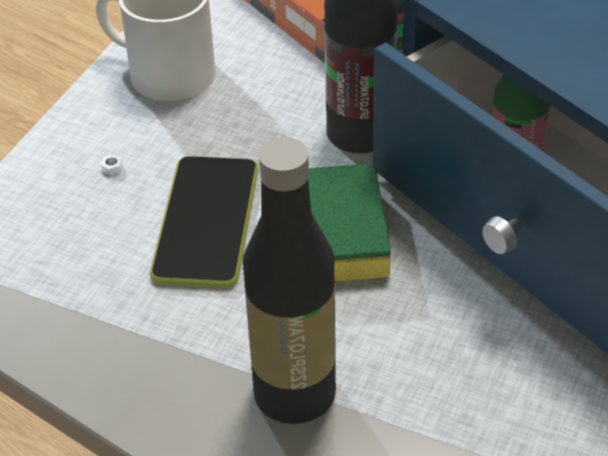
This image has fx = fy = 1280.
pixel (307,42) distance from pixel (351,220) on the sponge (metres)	0.263
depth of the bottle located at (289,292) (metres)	0.817
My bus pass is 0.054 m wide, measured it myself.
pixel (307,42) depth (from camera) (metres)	1.211
